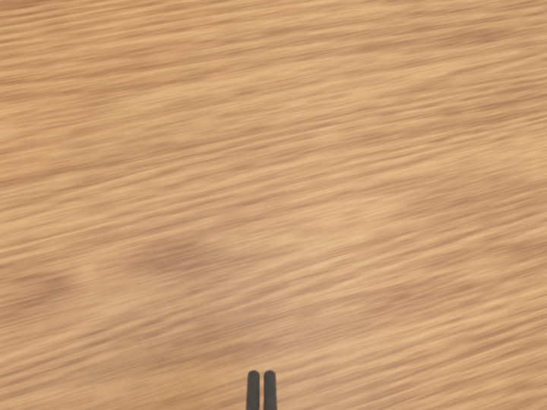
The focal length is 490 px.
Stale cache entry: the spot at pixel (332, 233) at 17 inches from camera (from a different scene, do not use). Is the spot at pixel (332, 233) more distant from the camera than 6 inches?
yes
